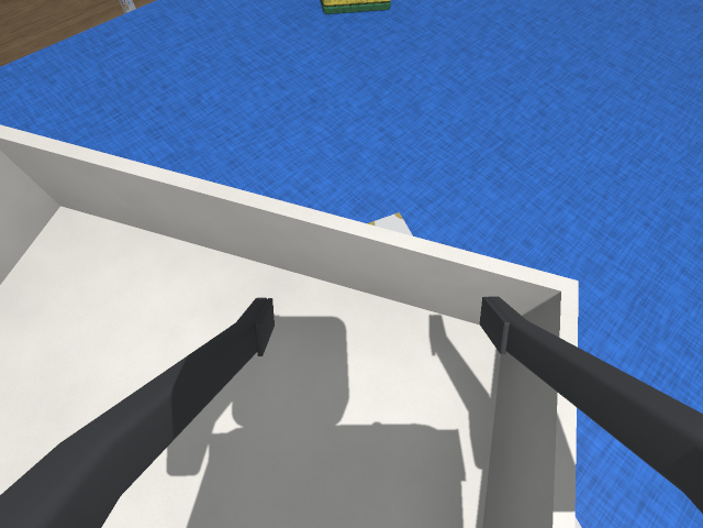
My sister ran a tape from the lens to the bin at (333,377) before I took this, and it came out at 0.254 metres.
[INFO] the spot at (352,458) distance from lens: 0.234 metres.
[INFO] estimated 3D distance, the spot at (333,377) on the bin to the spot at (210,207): 0.134 metres.
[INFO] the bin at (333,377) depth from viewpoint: 0.254 metres.
